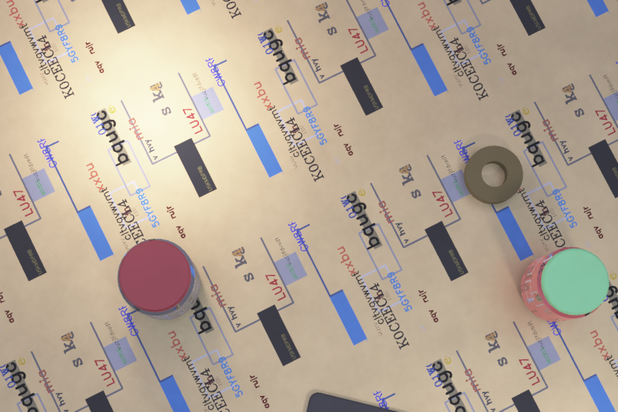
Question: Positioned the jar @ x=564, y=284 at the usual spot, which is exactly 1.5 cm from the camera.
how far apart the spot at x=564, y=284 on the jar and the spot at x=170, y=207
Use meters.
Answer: roughly 0.48 m

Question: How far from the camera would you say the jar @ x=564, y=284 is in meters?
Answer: 1.5 cm can't be right. It looks like about 1.48 m.

